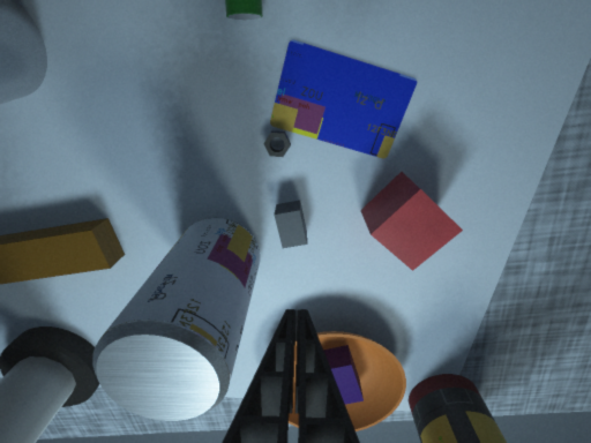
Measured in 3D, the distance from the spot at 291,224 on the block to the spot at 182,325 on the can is 0.107 m.
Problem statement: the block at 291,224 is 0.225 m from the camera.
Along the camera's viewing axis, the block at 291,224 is 0.225 m out.
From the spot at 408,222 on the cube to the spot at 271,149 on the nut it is 0.103 m.
